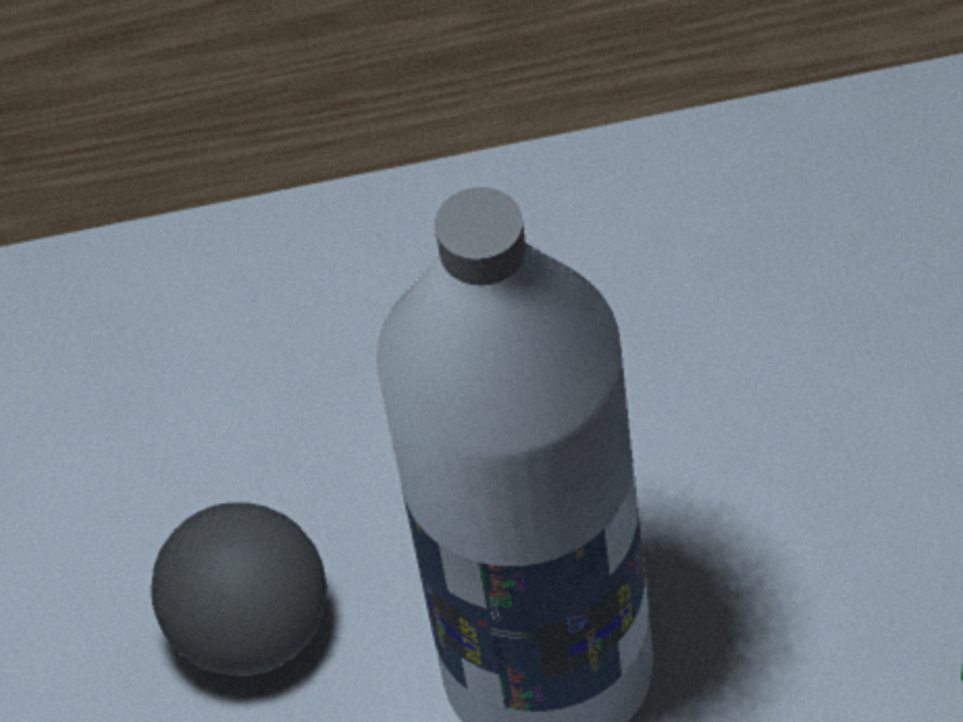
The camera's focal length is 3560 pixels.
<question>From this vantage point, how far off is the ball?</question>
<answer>Roughly 1.43 m.</answer>
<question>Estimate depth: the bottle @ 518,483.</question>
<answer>1.28 m from the camera.</answer>
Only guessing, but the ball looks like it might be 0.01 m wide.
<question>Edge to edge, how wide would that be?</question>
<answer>It measures about 0.07 m.</answer>
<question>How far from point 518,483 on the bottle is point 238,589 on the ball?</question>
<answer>Around 0.2 m.</answer>
